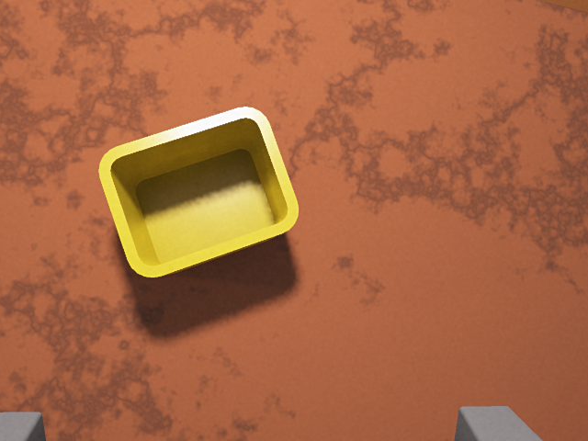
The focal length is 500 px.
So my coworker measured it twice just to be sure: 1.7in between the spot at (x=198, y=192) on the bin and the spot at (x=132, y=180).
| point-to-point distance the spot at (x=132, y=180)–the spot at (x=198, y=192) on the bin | 1.7in |
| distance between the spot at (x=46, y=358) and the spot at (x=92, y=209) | 3.8in |
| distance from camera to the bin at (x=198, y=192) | 12.8in |
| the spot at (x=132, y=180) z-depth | 11.9in |
